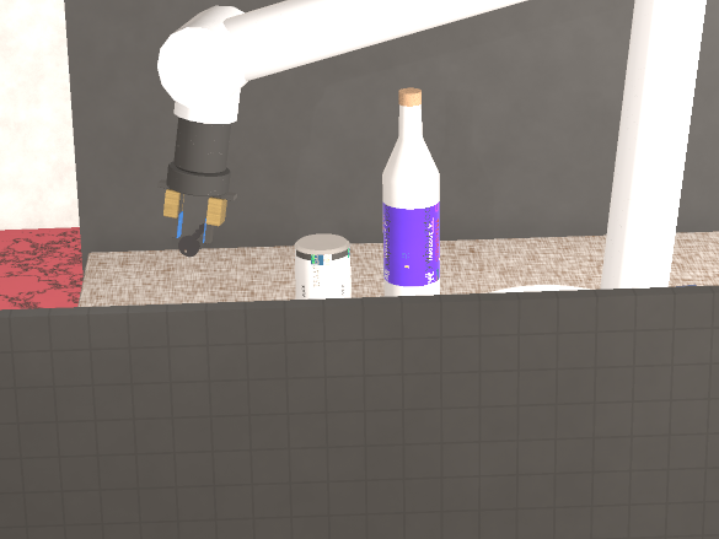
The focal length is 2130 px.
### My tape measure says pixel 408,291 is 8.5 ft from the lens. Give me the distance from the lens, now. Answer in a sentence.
The camera is separated from pixel 408,291 by 8.5 ft.

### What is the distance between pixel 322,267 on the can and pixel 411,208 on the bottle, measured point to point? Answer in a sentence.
Measured in 3D, the distance from pixel 322,267 on the can to pixel 411,208 on the bottle is 0.4 ft.

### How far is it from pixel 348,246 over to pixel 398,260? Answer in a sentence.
Taking depth into account, pixel 348,246 and pixel 398,260 are 0.2 ft apart.

